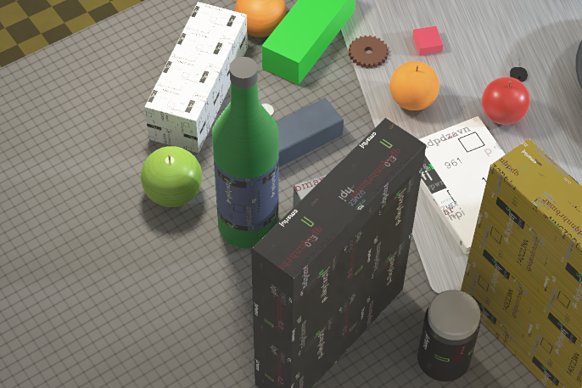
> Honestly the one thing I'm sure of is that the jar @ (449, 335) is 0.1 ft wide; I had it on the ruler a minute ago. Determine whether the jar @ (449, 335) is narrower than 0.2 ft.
yep
